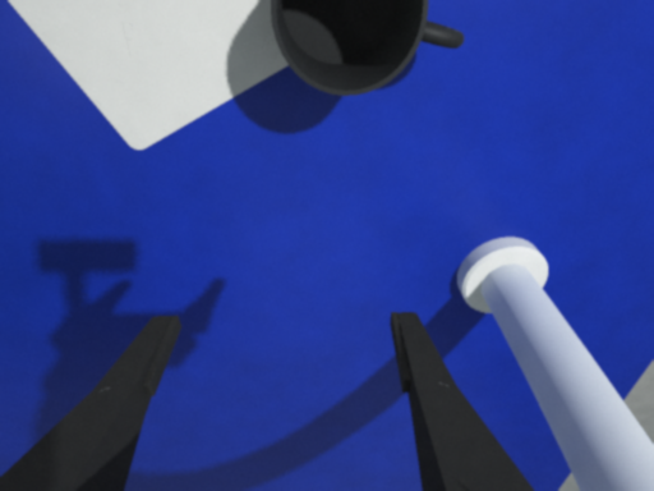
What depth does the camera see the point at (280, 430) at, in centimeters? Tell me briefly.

59 centimetres or so.

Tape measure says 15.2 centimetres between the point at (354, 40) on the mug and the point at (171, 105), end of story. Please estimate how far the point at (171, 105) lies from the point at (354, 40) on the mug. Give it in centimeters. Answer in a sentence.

It's 15.2 centimetres, as stated.

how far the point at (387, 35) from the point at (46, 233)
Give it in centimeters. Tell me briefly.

35.2 centimetres

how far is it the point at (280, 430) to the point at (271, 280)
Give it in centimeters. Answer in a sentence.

I get 27.9 centimetres.

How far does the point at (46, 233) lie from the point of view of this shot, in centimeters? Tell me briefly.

Depth: 38.5 centimetres.

